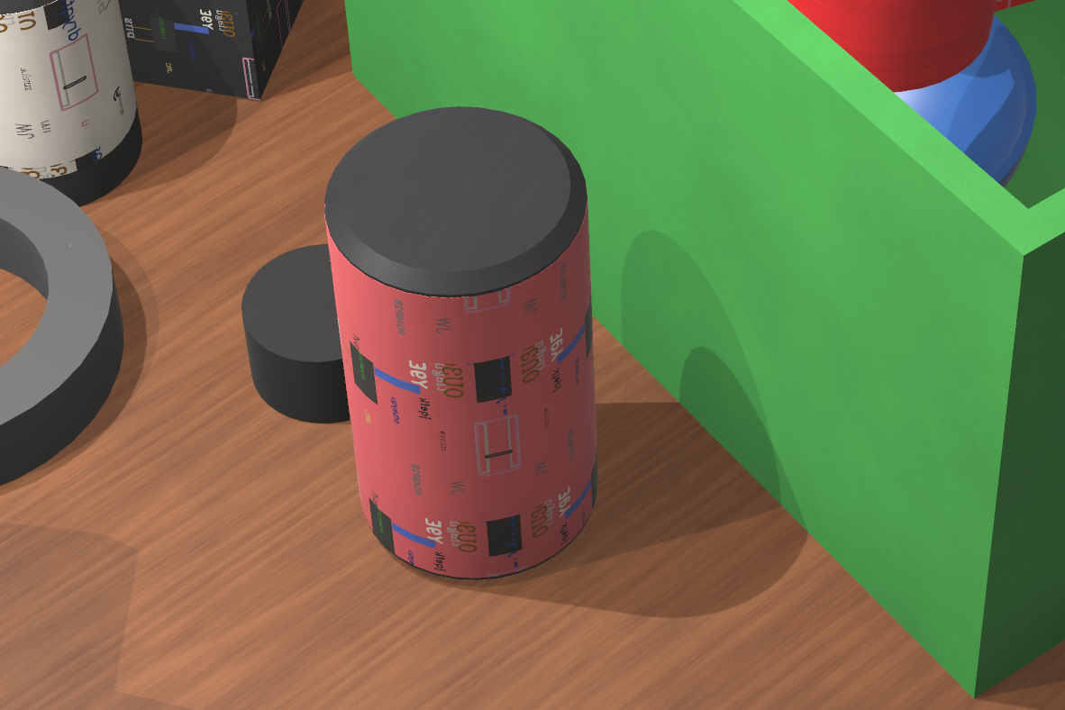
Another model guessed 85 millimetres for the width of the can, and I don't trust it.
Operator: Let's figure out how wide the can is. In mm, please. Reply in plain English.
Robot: 64 millimetres, roughly.
